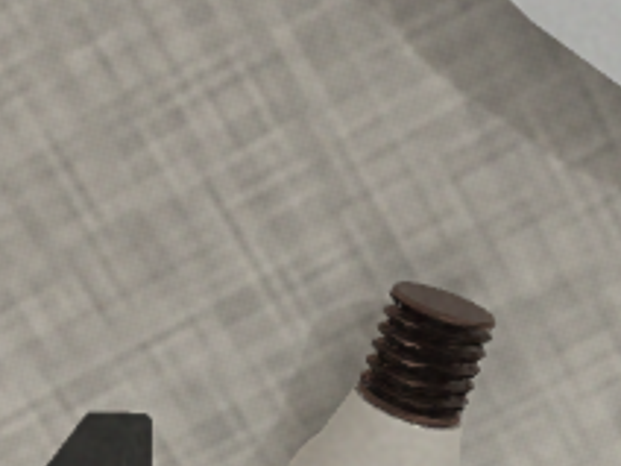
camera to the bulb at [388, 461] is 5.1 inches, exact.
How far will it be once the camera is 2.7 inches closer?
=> 2.4 inches
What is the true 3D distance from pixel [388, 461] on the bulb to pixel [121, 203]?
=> 1.8 inches
